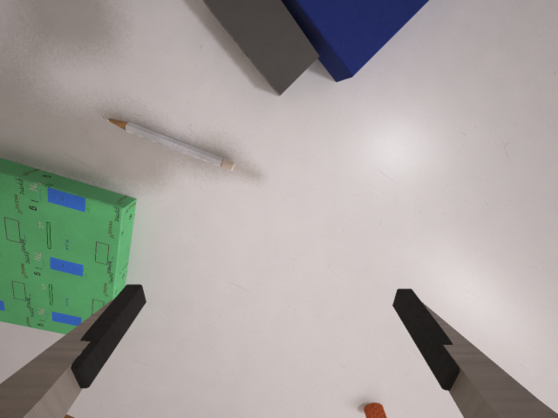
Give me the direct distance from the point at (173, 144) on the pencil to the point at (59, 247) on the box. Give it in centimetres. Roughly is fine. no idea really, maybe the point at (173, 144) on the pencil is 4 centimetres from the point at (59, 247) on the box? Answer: 13 centimetres.
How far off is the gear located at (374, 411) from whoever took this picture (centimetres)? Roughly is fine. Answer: 33 centimetres.
